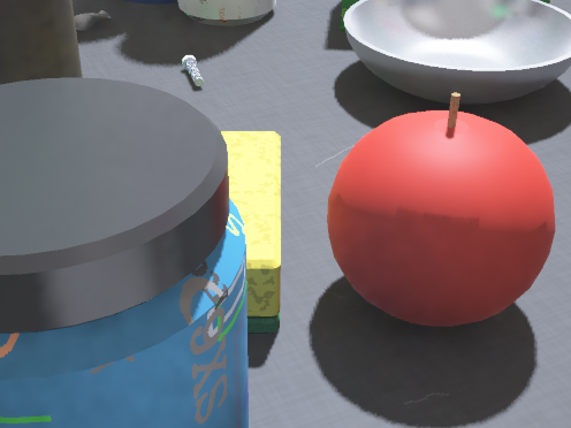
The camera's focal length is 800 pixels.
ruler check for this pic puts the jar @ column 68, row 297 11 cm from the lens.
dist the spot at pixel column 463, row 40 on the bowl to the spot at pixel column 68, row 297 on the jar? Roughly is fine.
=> Approximately 35 cm.
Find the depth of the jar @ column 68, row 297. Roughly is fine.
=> 11 cm.
